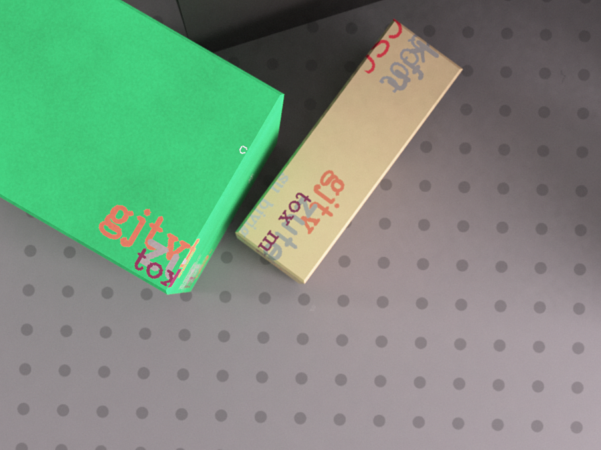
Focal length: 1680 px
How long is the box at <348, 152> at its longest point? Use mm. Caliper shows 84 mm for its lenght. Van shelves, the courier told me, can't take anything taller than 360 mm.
84 mm
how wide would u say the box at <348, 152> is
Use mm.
Roughly 26 mm
